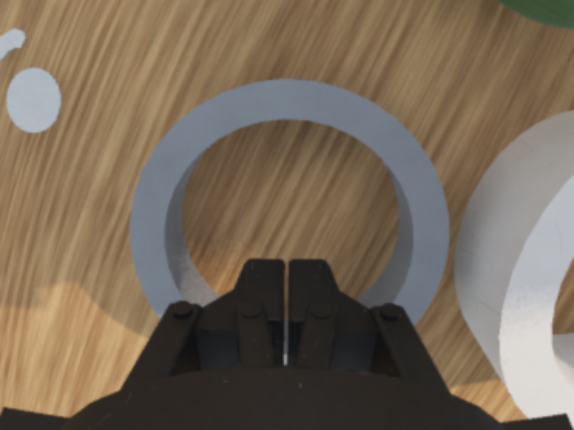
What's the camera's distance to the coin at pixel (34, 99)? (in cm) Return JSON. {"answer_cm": 16.2}
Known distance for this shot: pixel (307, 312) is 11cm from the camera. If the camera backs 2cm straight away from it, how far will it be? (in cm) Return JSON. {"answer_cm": 13}
